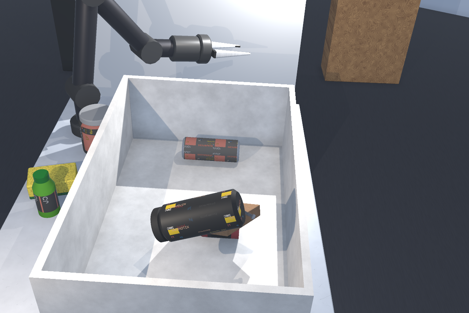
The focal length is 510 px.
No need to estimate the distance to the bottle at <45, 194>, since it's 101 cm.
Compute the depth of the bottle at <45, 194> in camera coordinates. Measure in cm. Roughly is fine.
101
